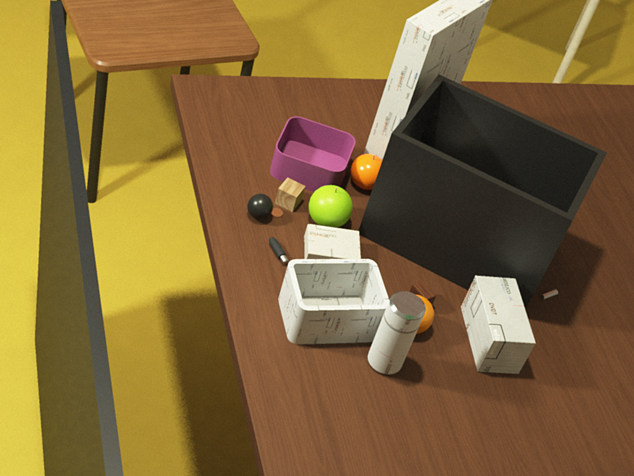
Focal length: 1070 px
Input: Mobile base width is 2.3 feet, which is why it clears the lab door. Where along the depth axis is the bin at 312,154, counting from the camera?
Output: 6.2 feet
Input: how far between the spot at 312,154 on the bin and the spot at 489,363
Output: 1.7 feet
